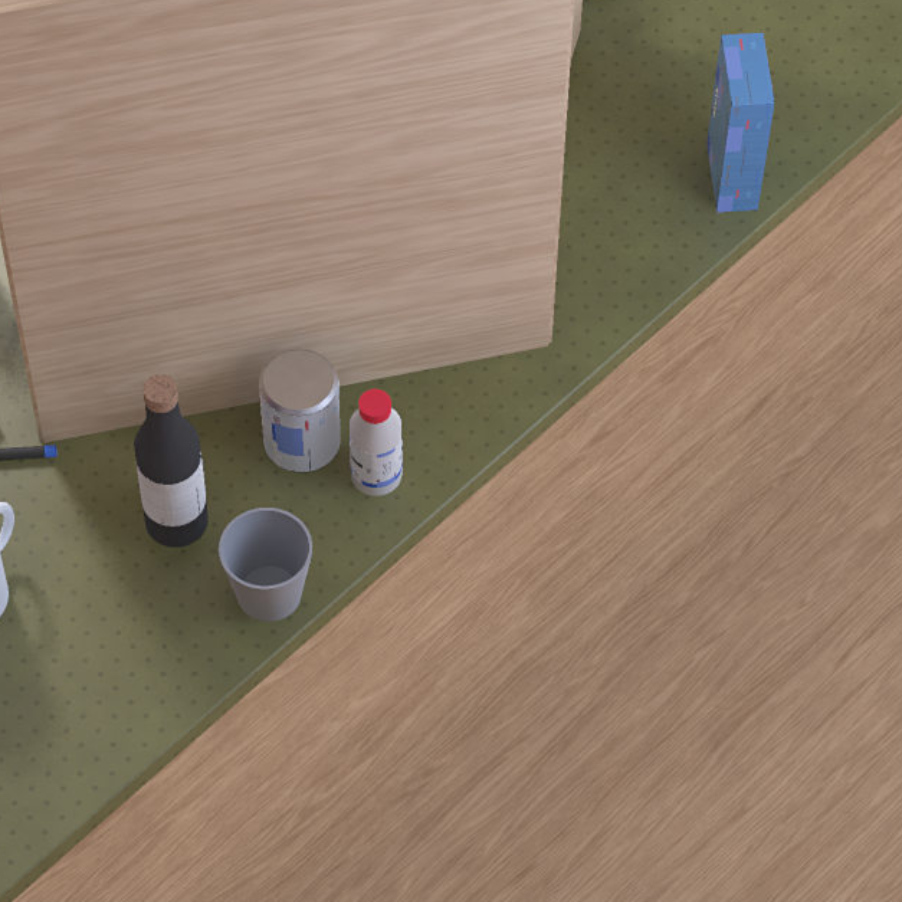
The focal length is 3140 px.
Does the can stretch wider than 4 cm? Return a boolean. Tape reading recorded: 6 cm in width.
True

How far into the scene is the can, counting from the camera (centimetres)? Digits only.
245

